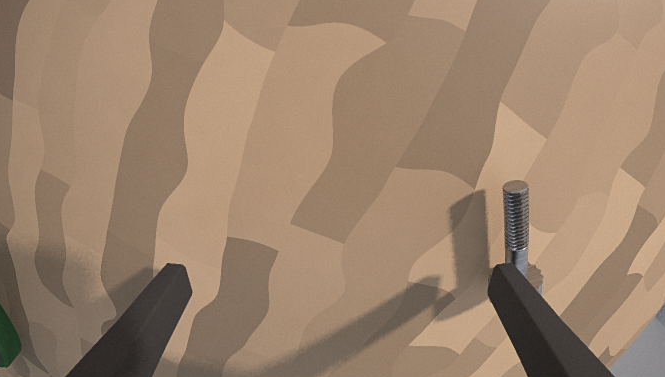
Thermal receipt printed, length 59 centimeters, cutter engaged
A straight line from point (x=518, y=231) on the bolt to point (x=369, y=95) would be 6 centimeters long.
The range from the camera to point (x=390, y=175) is 10 centimeters.
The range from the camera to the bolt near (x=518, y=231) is 9 centimeters.
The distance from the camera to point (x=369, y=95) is 9 centimeters.
